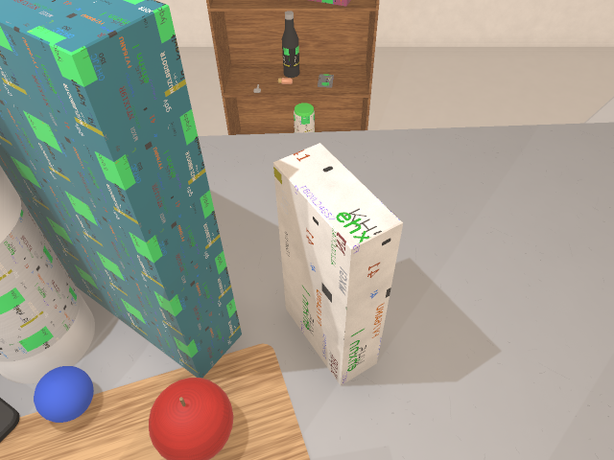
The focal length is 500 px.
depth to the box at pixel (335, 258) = 31.3 cm
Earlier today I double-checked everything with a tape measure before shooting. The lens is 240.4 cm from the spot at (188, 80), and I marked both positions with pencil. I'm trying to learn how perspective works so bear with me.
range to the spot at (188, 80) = 240.4 cm
